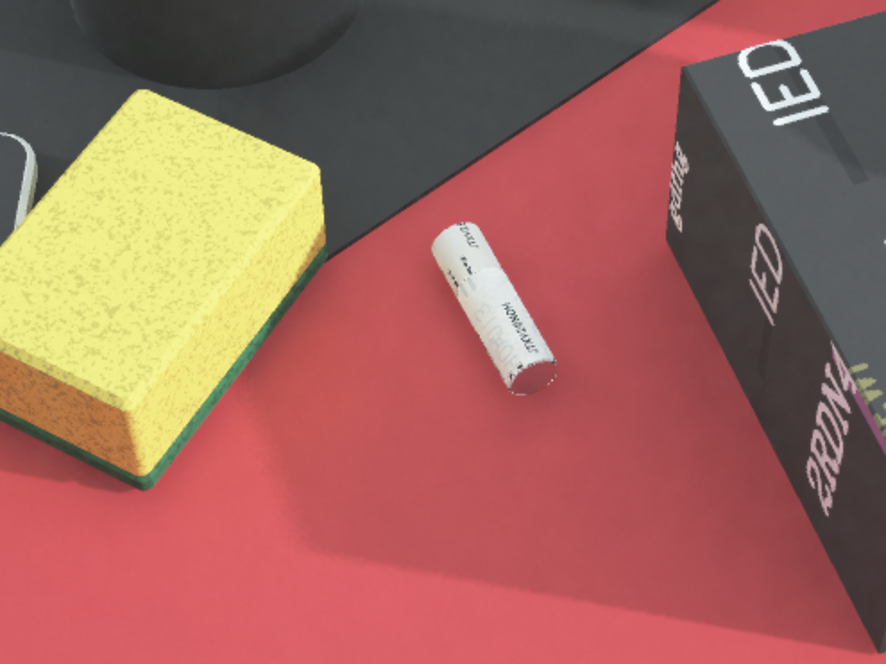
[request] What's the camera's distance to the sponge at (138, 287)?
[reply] About 23.7 in.
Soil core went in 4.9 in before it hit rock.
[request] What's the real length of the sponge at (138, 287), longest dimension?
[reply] About 3.8 in.
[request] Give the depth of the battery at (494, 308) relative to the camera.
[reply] About 24.8 in.
